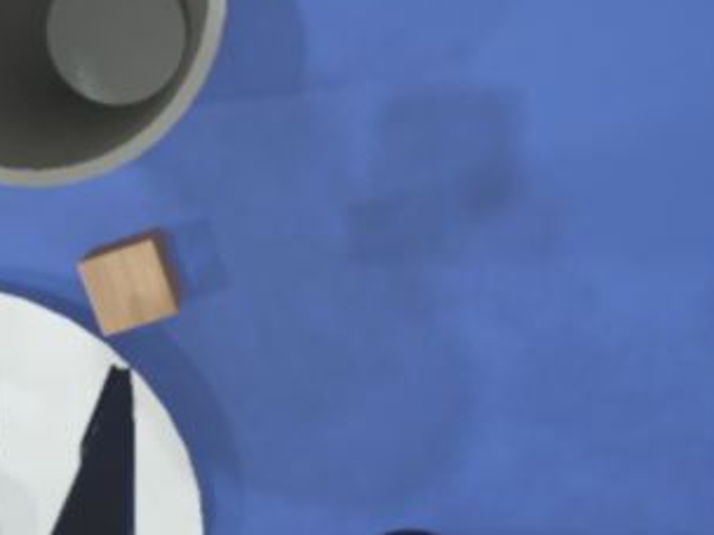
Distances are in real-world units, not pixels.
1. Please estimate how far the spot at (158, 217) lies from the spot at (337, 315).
Approx. 72mm
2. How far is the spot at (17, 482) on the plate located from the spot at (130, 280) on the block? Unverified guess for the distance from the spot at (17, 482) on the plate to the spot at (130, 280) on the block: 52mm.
Approx. 96mm
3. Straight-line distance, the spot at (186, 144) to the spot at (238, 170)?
Approx. 20mm
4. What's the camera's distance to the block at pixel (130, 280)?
Approx. 227mm
